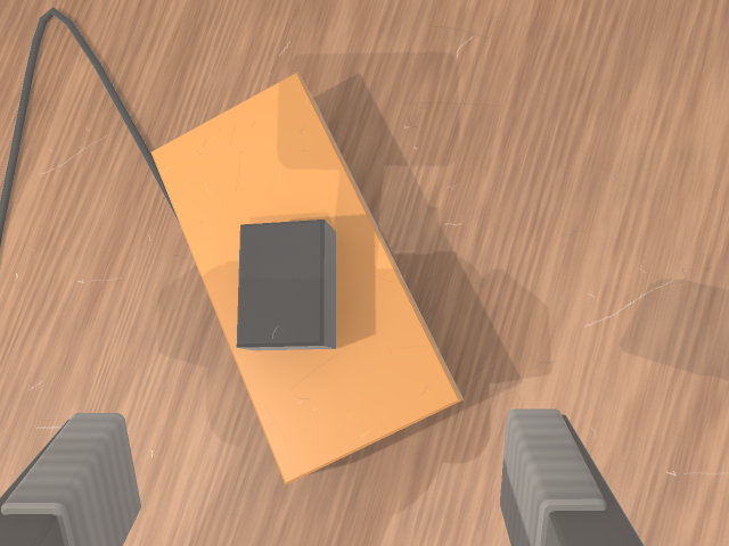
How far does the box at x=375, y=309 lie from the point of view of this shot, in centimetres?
21.4 centimeters
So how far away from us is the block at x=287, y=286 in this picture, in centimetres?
20.2 centimeters
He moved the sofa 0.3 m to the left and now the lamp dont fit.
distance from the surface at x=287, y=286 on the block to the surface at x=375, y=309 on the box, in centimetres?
3.3 centimeters
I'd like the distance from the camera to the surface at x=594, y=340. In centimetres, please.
22.4 centimeters
